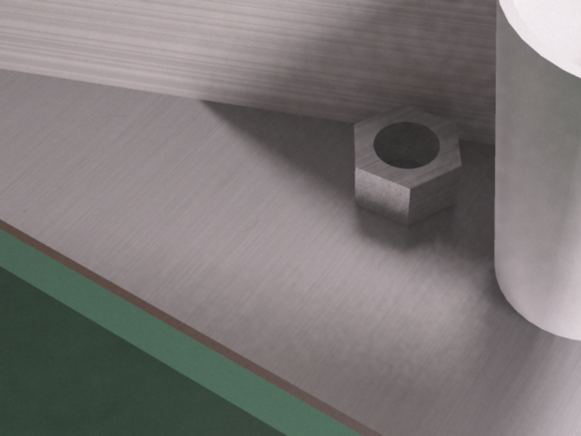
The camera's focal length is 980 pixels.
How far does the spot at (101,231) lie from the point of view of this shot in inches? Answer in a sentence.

The camera sees the spot at (101,231) at a depth of 12.2 in.

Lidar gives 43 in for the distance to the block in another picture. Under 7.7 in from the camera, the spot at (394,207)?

No.

